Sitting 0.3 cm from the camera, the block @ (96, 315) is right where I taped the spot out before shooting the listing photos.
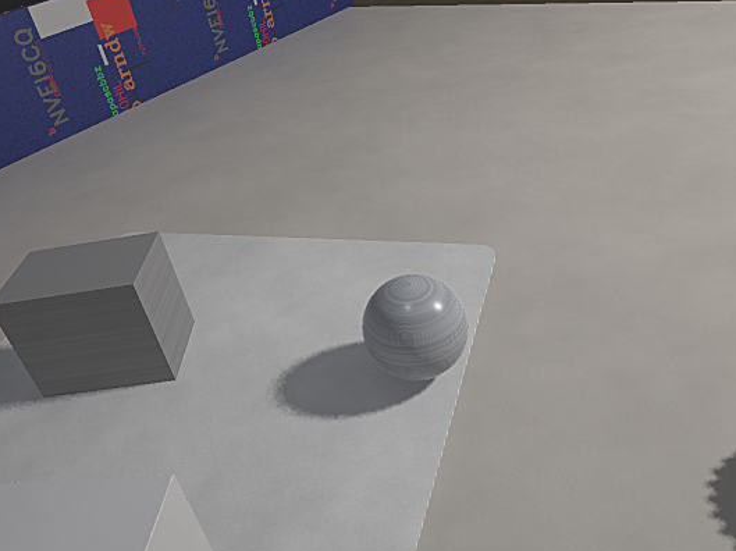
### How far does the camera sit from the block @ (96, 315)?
It looks closer to 0.301 meters, so I'd double-check that 0.3 cm.

